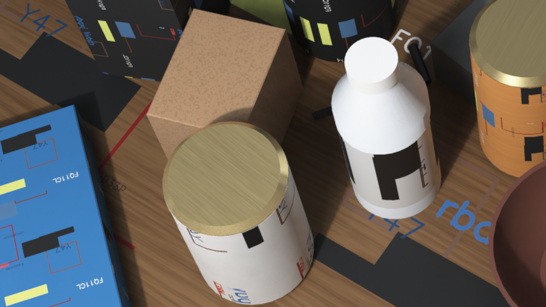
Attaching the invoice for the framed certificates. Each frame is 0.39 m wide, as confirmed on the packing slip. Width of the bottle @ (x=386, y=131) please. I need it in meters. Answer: Around 0.06 m
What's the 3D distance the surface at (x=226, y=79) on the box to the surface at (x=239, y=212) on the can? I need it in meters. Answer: Around 0.12 m
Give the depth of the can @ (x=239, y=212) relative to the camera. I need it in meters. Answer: Around 0.89 m
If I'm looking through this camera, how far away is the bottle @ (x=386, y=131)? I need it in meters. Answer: Around 0.9 m
